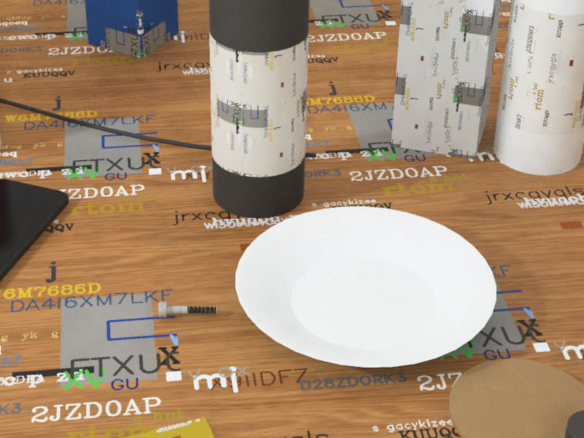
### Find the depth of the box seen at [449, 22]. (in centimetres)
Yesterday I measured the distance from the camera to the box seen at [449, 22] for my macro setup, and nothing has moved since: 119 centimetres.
119 centimeters

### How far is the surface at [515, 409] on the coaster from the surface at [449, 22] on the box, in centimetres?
40.3 centimeters

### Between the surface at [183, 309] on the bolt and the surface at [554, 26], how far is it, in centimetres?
43.3 centimeters

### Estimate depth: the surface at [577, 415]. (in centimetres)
79.2 centimeters

